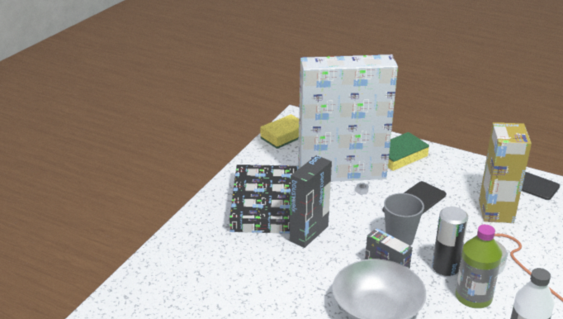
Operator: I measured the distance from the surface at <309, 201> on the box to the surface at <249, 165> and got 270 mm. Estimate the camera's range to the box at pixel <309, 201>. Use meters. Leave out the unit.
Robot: 1.56
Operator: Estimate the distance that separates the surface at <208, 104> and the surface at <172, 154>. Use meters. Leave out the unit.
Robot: 0.4
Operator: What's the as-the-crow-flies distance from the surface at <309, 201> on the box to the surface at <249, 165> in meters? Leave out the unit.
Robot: 0.27
